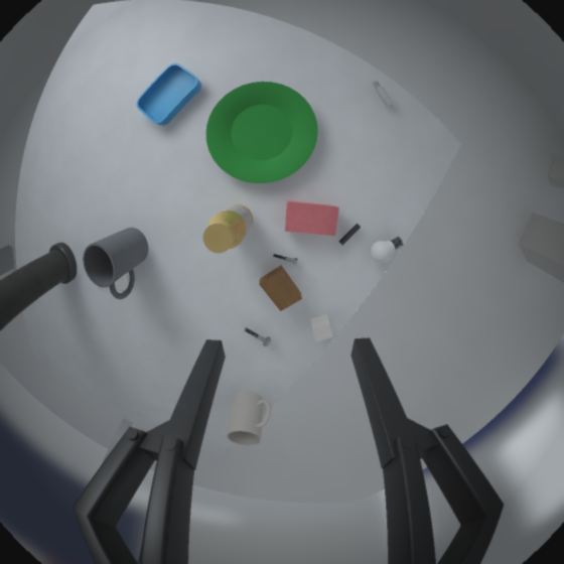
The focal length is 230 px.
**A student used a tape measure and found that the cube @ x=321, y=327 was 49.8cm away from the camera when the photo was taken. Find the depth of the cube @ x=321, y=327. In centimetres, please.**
49.8cm

